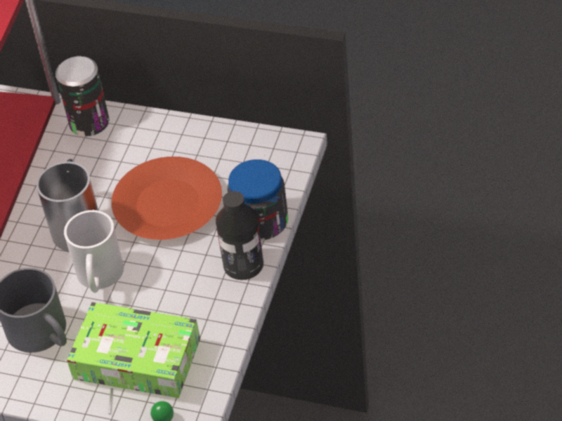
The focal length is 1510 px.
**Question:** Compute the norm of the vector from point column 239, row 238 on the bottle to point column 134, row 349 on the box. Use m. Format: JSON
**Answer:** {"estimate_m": 0.22}

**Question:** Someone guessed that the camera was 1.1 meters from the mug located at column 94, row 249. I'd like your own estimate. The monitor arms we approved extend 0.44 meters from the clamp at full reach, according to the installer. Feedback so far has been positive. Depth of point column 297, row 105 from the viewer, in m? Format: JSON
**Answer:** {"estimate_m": 2.49}

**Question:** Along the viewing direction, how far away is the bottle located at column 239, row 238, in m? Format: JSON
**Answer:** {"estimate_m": 2.13}

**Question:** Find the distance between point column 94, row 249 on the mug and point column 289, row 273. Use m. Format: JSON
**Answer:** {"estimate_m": 0.75}

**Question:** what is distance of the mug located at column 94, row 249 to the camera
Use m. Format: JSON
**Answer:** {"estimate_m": 2.15}

